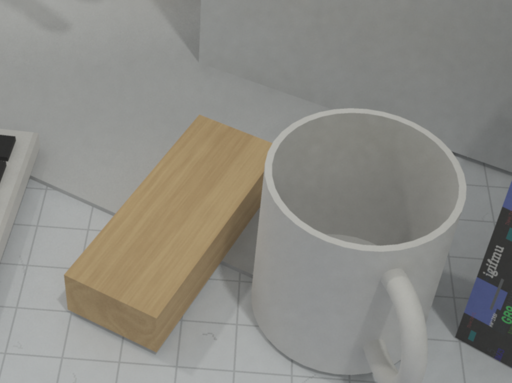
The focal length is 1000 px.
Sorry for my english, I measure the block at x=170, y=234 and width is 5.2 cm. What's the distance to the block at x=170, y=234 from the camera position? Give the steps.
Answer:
Actual size = 5.2 cm (your figure)
Edges: (129, 197), (220, 262)
Size in pixels = sqrt((220 - 129)^2 + (262 - 197)^2) = 112 px
Depth = focal length * actual size / size in pixels = 1000 * 5.2 / 112 = 46.4 cm
